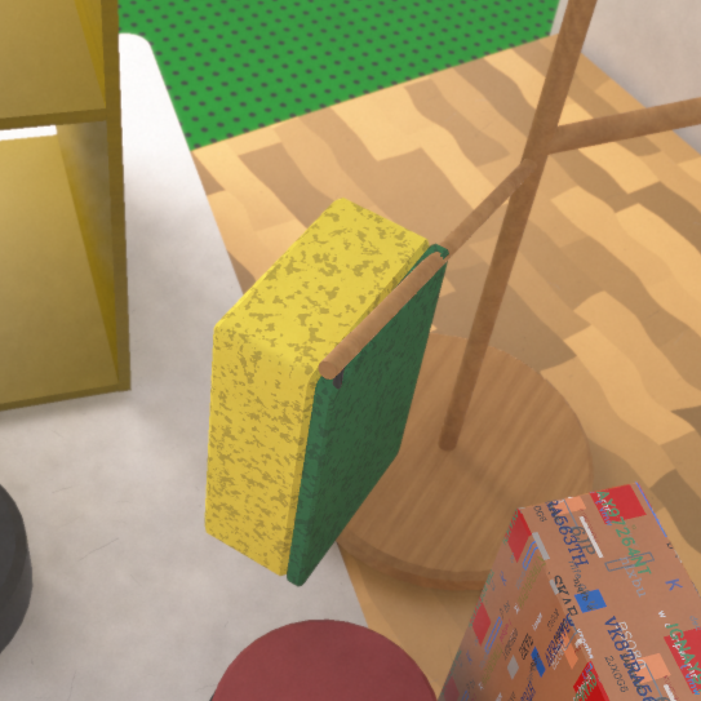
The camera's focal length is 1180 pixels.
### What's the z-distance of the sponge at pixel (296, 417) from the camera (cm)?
32.7

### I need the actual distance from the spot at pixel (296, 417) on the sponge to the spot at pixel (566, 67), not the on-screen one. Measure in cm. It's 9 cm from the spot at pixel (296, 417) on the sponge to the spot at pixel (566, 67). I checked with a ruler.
9

